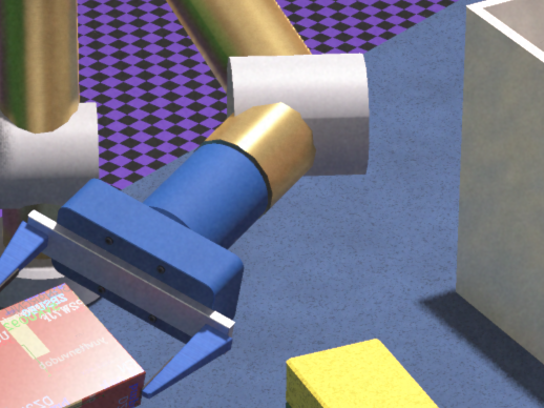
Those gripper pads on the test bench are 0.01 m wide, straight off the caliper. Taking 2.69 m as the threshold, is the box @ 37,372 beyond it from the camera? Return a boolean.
false

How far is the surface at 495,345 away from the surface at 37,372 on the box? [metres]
approx. 0.63 m

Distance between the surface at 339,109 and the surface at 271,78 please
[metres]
approx. 0.04 m

